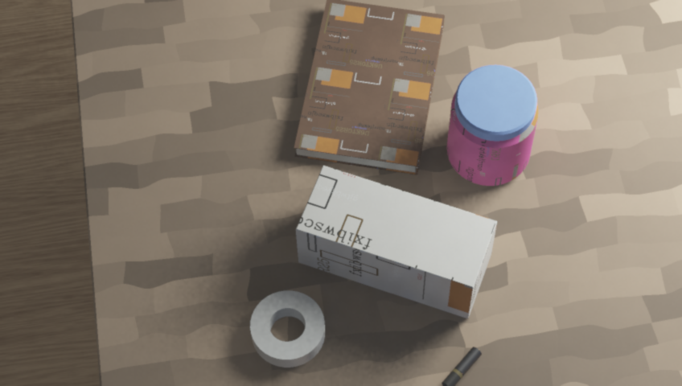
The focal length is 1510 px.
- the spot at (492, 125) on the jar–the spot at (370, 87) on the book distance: 0.16 m
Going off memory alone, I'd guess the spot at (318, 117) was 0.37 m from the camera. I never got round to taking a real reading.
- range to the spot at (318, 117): 1.43 m
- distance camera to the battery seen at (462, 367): 1.32 m
